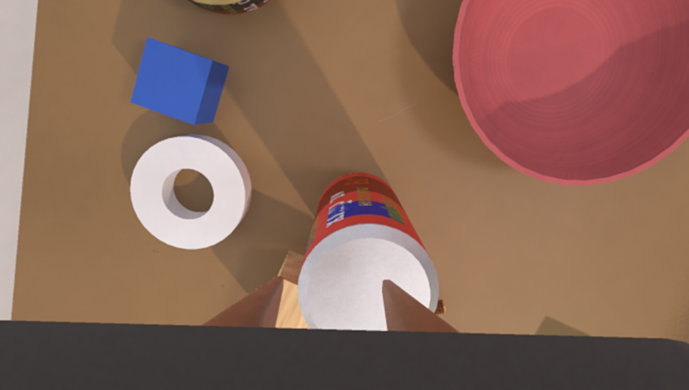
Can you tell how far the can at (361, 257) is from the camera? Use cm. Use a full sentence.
Along the camera's viewing axis, the can at (361, 257) is 16.1 centimetres out.
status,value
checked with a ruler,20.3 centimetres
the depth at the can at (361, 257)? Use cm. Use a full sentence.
Along the camera's viewing axis, the can at (361, 257) is 20.3 centimetres out.
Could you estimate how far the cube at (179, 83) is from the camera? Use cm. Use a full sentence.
The camera is separated from the cube at (179, 83) by 30.8 centimetres.
